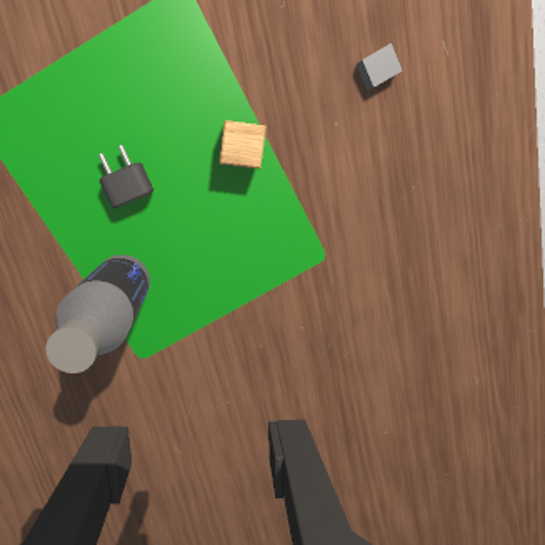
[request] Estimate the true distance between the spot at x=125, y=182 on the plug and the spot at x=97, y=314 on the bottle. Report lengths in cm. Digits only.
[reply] 13.2
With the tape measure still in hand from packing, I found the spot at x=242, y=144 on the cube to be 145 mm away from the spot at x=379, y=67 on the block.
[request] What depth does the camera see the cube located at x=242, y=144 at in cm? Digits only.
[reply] 35.1
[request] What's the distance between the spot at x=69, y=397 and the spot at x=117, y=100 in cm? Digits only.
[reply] 31.9
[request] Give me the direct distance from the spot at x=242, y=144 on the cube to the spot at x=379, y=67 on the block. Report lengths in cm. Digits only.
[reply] 14.5
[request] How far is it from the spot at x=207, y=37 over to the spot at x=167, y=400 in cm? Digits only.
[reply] 37.6
